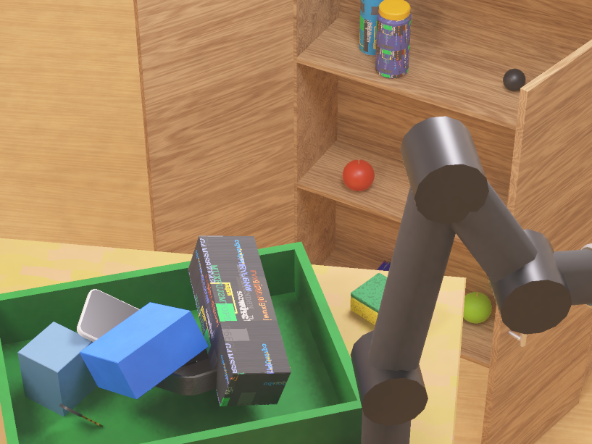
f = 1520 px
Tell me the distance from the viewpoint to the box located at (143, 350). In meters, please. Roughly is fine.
In camera coordinates, the box located at (143, 350) has a depth of 1.7 metres.
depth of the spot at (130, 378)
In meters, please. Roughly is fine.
Along the camera's viewing axis, the spot at (130, 378) is 1.7 metres out.
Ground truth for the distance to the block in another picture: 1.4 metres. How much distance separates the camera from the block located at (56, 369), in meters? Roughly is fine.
The block located at (56, 369) has a depth from the camera of 1.8 metres.
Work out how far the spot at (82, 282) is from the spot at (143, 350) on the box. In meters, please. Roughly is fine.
The spot at (143, 350) on the box and the spot at (82, 282) are 0.2 metres apart.
